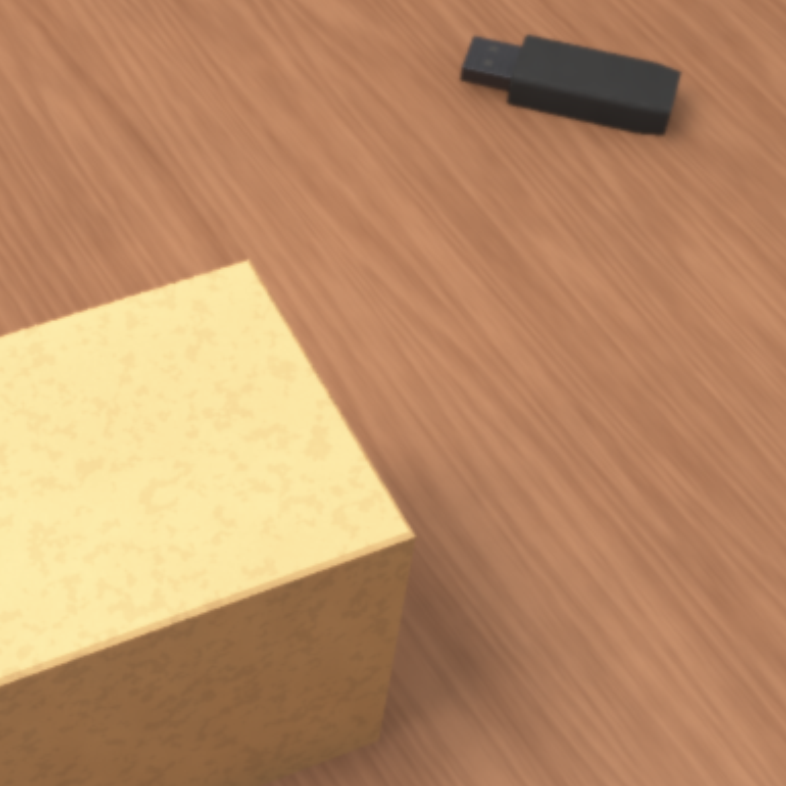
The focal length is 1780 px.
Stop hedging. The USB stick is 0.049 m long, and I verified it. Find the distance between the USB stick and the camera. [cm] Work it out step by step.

True size = 4.9 cm (your figure)
Edges: (466, 57), (673, 104)
Apparent size = sqrt((673 - 466)^2 + (104 - 57)^2) = 212 px
Distance = focal length * true size / apparent size = 1780 * 4.9 / 212 = 41.1 cm
